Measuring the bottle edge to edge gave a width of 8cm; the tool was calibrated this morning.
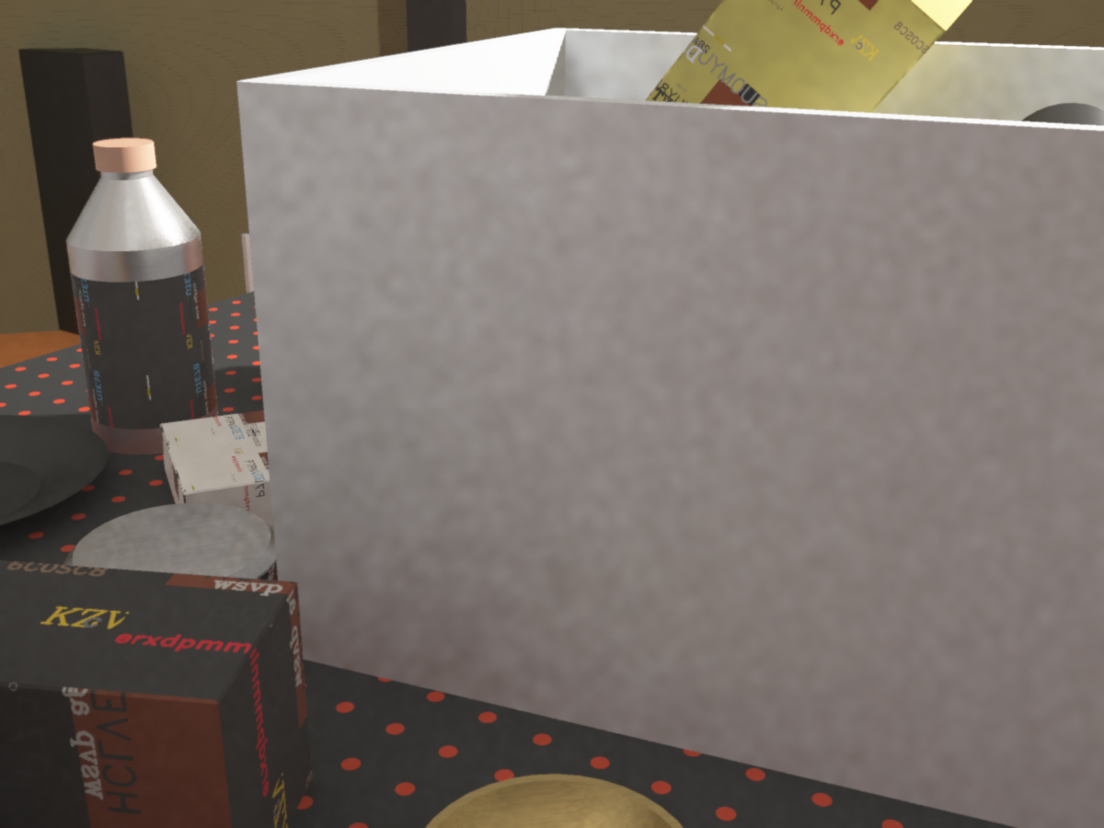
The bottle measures 8cm across.
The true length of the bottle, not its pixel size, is 20cm.
